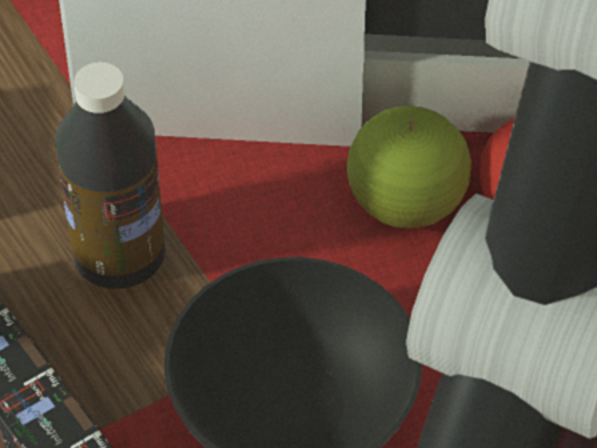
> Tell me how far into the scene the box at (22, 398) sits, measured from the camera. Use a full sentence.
The box at (22, 398) is at a depth of 1.24 m.
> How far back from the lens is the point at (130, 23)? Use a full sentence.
The distance from the camera to the point at (130, 23) is 1.33 m.
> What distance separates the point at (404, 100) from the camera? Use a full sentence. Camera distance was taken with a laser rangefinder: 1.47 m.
The distance between the lens and the point at (404, 100) is 1.47 m.
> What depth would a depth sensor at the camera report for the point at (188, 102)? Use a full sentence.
The camera is separated from the point at (188, 102) by 1.47 m.
